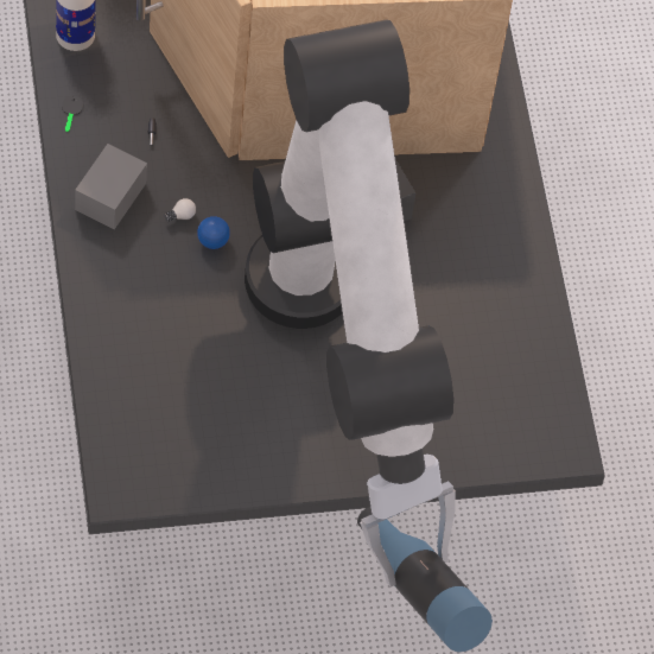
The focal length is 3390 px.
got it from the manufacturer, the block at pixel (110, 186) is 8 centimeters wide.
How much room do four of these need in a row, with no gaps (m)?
That comes to 0.32 m.
